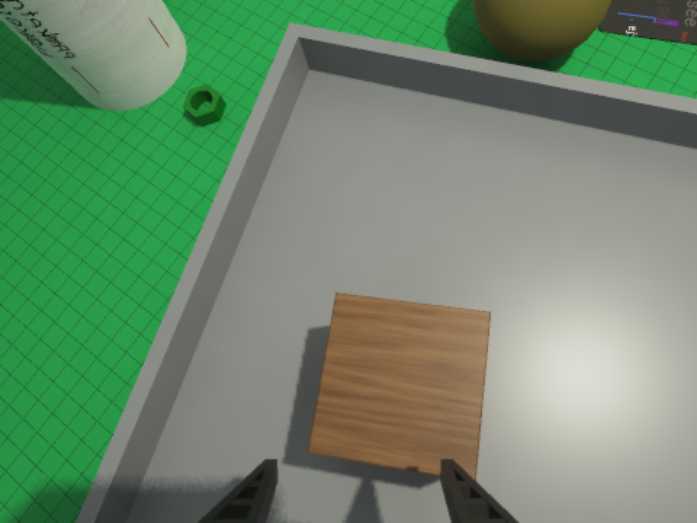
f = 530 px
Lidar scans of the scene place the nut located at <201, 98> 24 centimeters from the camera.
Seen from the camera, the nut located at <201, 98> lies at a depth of 24 centimeters.
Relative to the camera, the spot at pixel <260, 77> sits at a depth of 24 centimeters.
